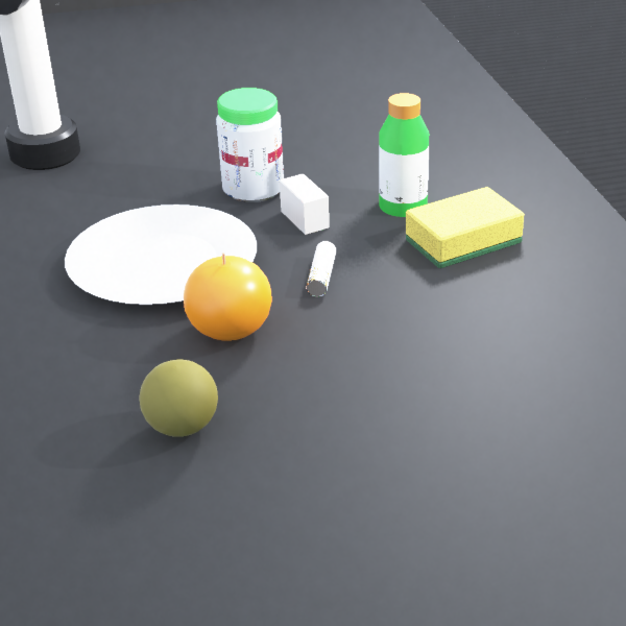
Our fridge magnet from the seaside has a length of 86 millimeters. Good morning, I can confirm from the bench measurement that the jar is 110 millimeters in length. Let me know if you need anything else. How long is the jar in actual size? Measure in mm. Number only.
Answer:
110
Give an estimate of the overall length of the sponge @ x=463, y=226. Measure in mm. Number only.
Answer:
105
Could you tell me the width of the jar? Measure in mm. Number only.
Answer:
59
